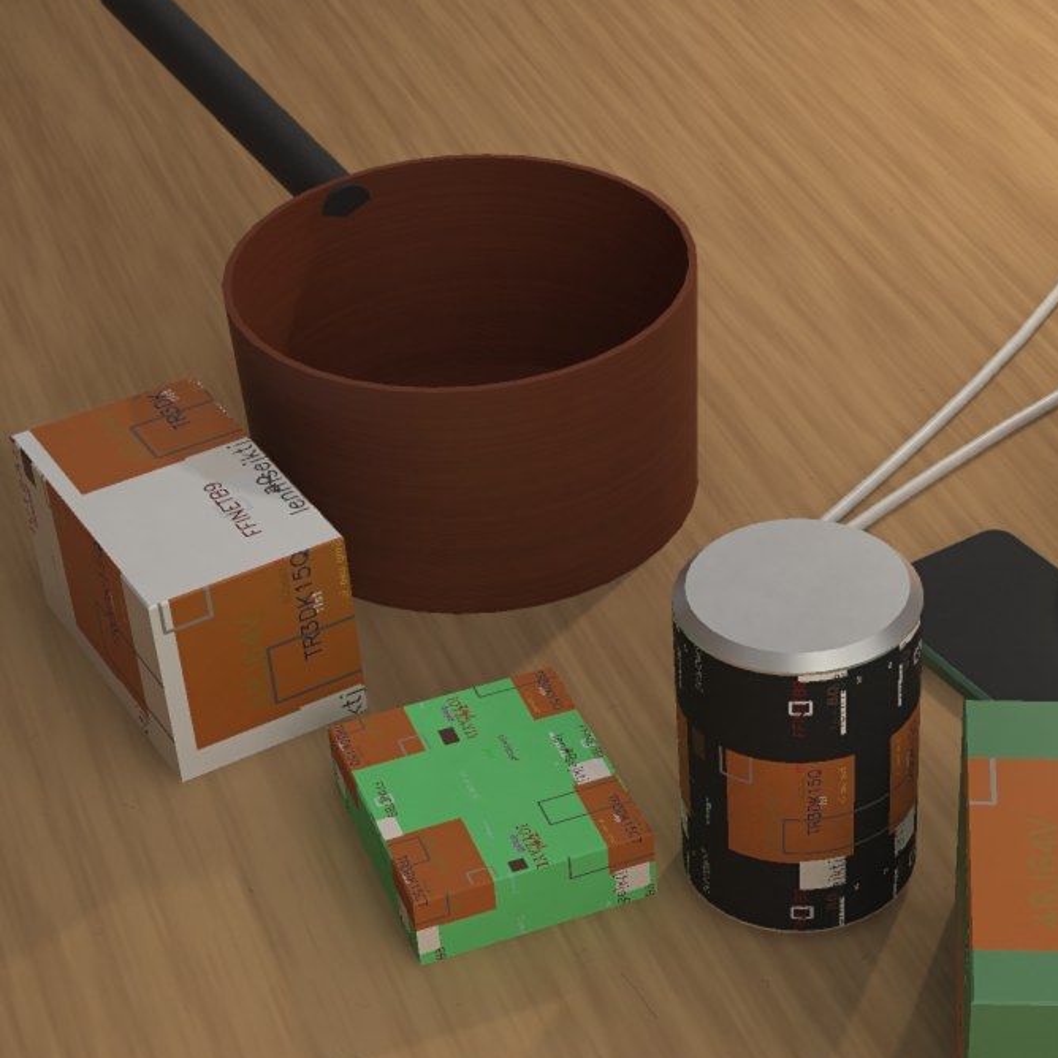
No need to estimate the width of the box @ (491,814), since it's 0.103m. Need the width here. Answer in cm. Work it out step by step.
Physical span: about 10.3 cm (given)
No estimate is needed, so the answer is 10.3 cm.
